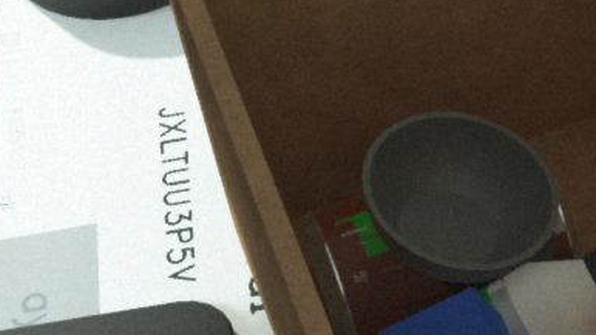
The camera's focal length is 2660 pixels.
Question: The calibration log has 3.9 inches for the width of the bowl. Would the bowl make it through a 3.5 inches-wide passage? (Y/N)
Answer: N

